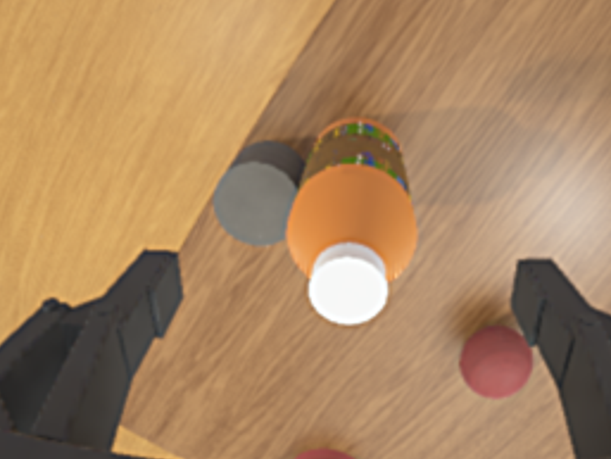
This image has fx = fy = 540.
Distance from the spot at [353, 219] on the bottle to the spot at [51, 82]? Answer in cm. 108.4cm
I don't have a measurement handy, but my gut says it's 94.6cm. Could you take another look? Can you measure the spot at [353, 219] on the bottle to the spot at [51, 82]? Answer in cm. 108.4cm
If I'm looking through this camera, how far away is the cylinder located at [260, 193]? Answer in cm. 32.3cm
